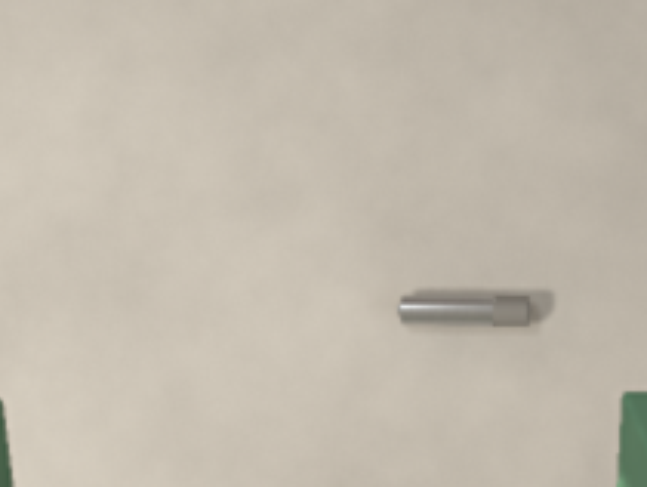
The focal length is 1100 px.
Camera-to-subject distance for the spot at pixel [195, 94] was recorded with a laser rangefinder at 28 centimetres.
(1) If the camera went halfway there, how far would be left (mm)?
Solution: It works out to 140mm.
